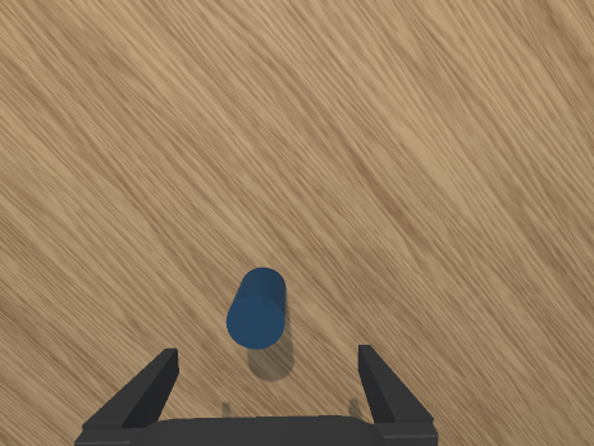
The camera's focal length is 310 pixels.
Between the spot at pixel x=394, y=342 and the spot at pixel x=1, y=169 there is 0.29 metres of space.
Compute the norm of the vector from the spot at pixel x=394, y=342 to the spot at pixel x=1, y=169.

0.29 metres

